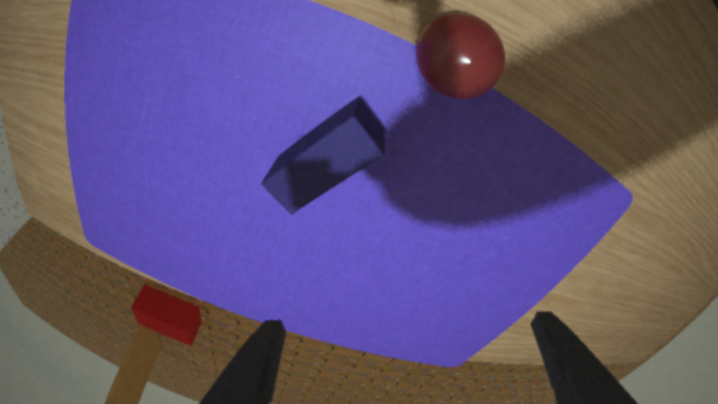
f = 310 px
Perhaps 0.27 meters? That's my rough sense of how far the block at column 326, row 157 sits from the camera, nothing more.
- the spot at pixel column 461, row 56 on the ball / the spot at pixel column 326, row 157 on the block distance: 0.103 meters
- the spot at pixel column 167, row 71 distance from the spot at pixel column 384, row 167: 0.205 meters
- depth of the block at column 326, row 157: 0.199 meters
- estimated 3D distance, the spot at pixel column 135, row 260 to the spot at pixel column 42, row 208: 0.216 meters
